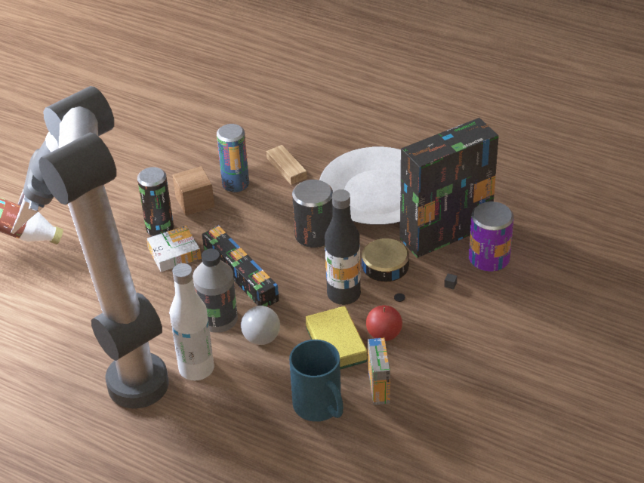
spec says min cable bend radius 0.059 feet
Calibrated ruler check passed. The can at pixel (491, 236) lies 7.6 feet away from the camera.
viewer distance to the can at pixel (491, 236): 7.6 feet.
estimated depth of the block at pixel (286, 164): 8.5 feet.
